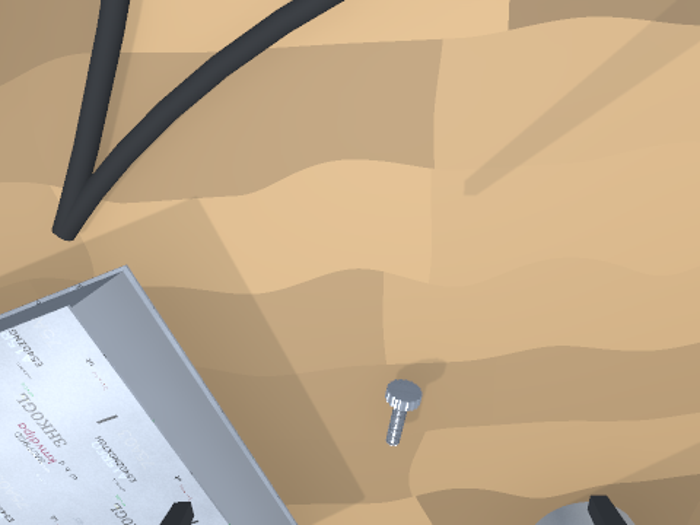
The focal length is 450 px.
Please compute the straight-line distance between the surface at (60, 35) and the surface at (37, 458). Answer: Straight line: 14 centimeters.
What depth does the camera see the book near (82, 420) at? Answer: Around 16 centimeters.
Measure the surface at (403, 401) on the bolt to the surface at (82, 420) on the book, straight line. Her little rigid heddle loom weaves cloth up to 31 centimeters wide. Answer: Somewhere around 11 centimeters.
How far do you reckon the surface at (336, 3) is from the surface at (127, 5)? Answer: I get 6.1 centimeters.
